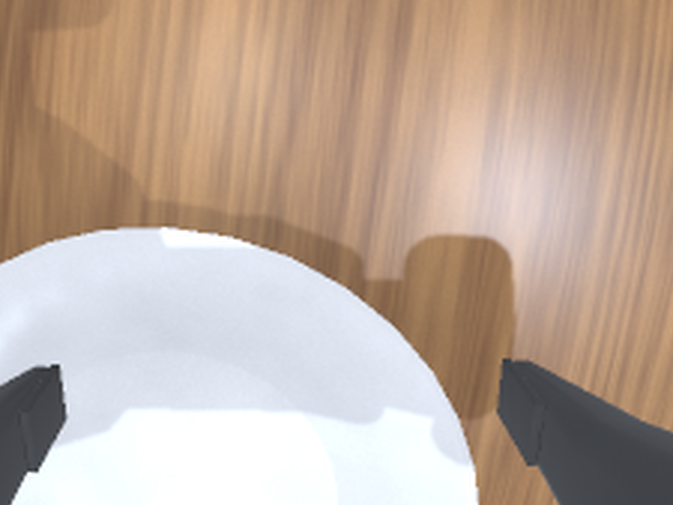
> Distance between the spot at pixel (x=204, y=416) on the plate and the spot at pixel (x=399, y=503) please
My estimate is 2 inches.
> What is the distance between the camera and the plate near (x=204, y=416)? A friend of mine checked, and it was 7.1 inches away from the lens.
7.1 inches, as you mentioned.
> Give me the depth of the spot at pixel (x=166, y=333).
It's 6.8 inches away.
